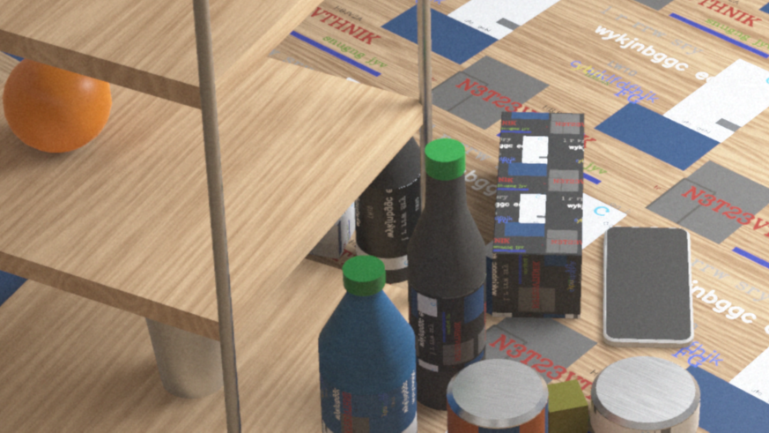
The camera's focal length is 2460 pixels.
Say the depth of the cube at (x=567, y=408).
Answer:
About 1.89 m.
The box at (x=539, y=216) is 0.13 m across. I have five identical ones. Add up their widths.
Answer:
0.65 m.
